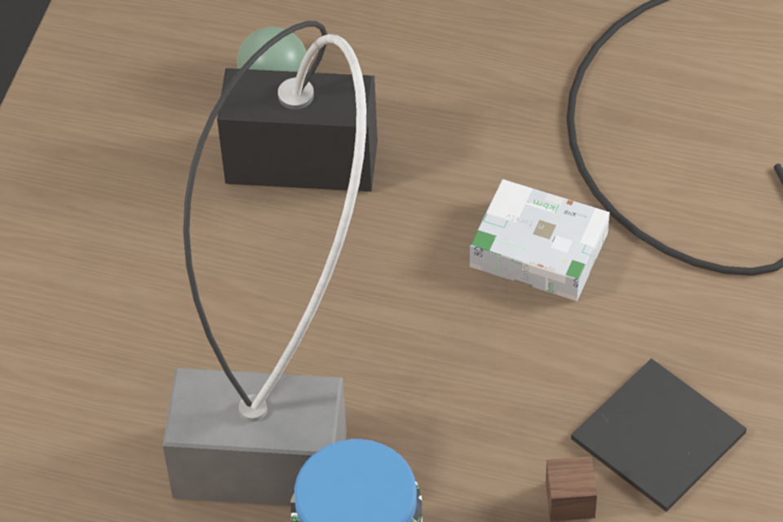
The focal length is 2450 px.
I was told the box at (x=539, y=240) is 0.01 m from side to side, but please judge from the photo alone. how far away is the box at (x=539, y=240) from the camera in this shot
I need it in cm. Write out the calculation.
Actual size ~ 9.0 cm
Edges: (482, 221), (595, 257)
Size in pixels = sqrt((595 - 482)**2 + (257 - 221)**2) = 119 px
Distance = focal length * actual size / size in pixels = 2450 * 9.0 / 119 = 185.3 cm
